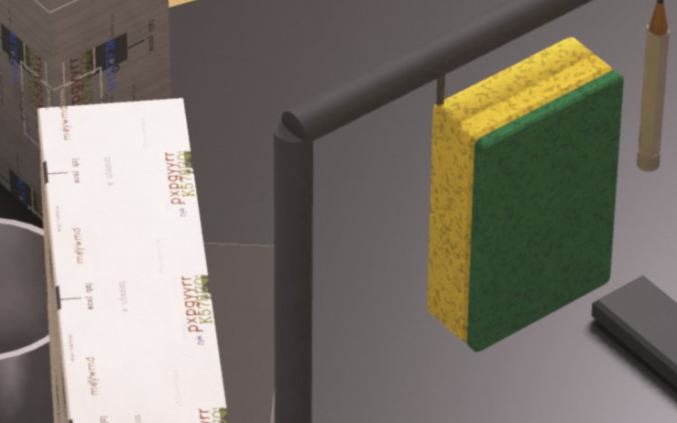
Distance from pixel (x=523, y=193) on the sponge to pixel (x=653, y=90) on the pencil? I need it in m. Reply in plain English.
The straight-line distance between pixel (x=653, y=90) on the pencil and pixel (x=523, y=193) on the sponge is 0.09 m.

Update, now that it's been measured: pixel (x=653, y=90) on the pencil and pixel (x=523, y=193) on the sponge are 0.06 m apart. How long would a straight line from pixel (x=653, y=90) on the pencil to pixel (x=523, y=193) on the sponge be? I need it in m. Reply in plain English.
Pixel (x=653, y=90) on the pencil and pixel (x=523, y=193) on the sponge are 0.06 m apart.

